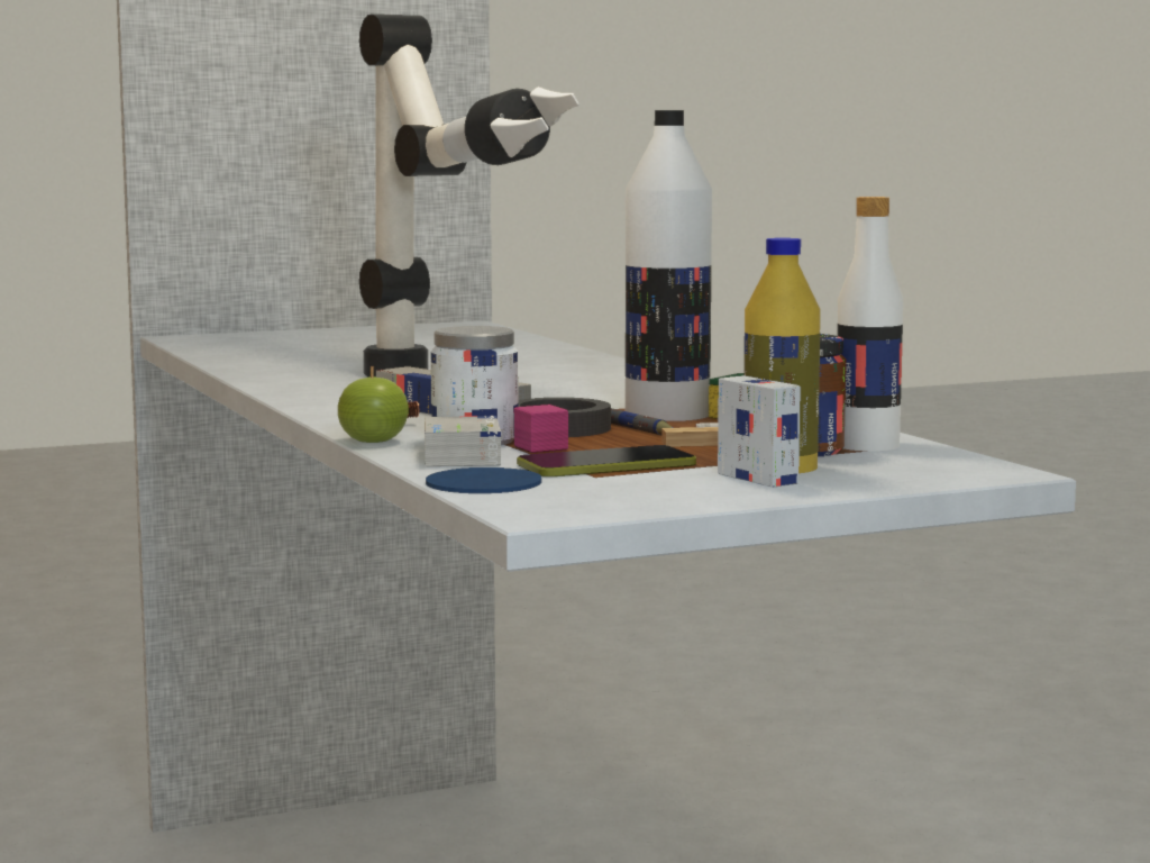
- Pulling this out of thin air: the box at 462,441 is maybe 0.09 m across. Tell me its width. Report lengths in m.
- That'd be about 0.07 m.
